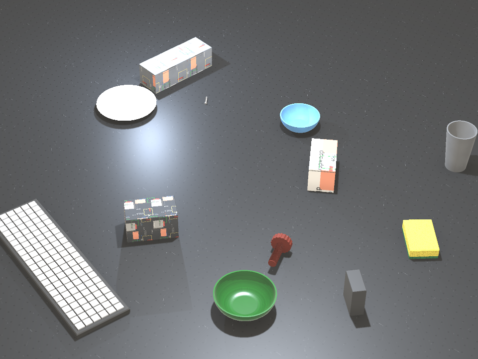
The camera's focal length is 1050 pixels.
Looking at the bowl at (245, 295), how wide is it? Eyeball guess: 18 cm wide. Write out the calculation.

Depth ≈ 227.7 cm
Opposite edges: (213, 295), (276, 295)
Span in pixels = 276 - 213 = 63 px
Actual span = depth × span in pixels / focal length = 227.7 × 63 / 1050 = 13.7 cm
